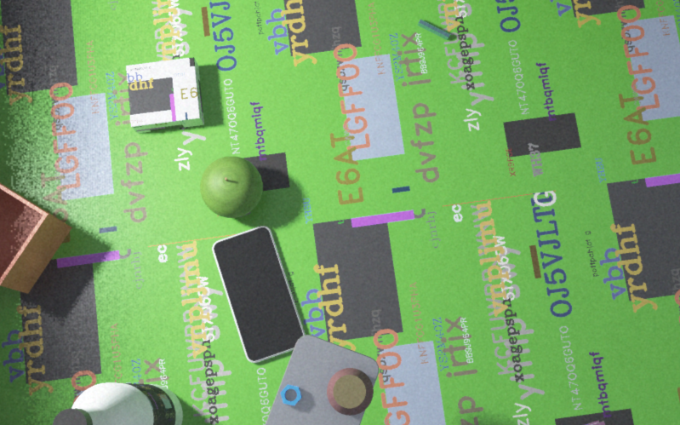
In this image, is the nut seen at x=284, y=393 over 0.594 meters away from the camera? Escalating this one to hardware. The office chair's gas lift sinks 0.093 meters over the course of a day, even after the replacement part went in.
Yes
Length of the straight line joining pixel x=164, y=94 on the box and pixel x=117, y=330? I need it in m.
0.293 meters
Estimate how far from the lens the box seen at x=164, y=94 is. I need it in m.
1.131 meters
